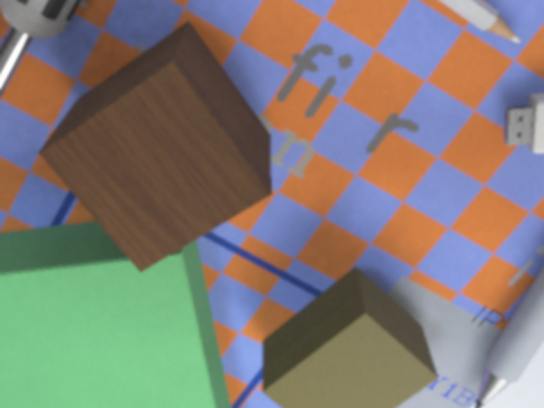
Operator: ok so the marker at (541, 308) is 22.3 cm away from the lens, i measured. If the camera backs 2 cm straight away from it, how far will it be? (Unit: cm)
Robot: Going by the figure you gave, it's 24.3 cm.
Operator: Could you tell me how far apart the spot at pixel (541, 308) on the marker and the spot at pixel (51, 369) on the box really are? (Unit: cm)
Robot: Straight line: 14.4 cm.
